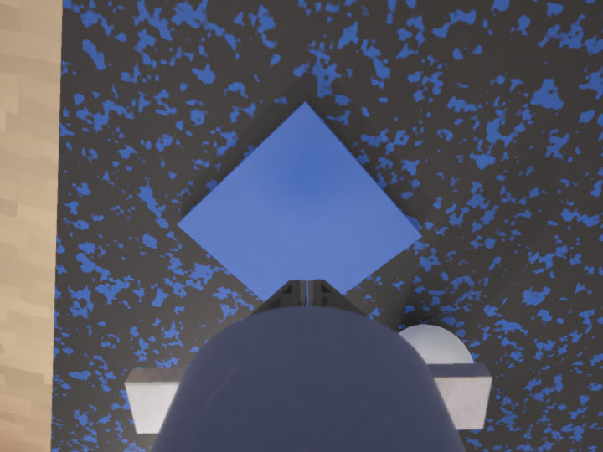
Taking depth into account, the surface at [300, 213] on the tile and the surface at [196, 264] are 2.8 in apart.
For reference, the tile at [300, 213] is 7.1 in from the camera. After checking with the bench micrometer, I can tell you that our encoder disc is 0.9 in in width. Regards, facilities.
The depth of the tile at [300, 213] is 7.1 in.
